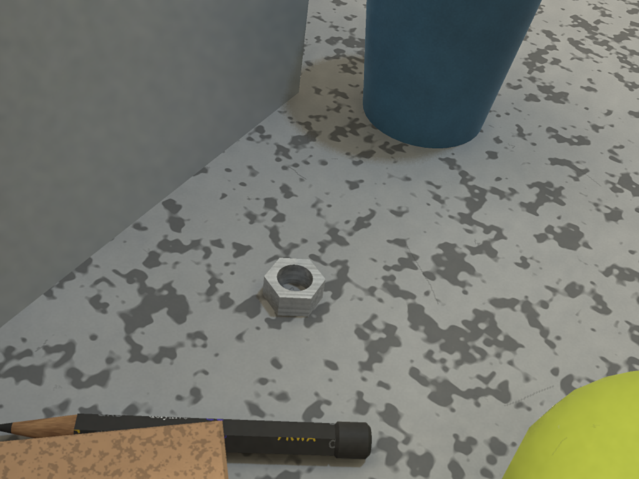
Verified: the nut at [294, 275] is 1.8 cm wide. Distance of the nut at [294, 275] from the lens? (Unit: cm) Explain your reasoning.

True size = 1.8 cm (from the question)
Edge pixels: (263, 285), (323, 288)
Apparent size = √((323 - 263)² + (288 - 285)²) = 60 px
Focal length ≈ 780 px
Depth = focal length × true size / apparent size = 780 × 1.8 / 60 = 23.4 cm
